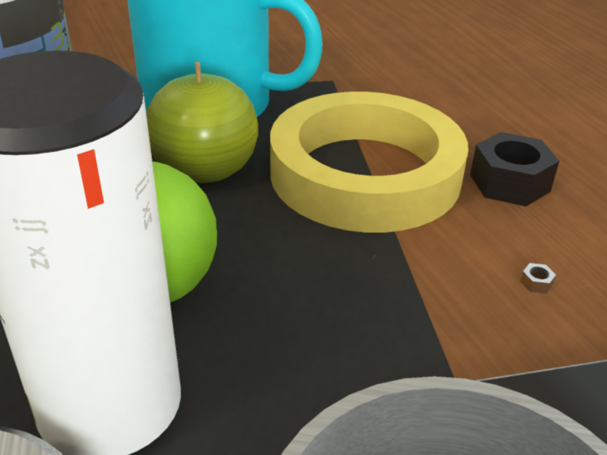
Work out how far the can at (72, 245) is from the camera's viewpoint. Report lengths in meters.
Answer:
0.19 m
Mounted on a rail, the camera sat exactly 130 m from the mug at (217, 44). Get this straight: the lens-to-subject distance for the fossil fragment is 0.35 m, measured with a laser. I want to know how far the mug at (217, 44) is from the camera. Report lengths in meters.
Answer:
That 130 m doesn't fit this picture. I'd estimate 0.404 m.
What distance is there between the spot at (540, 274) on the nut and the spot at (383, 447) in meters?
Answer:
0.206 m
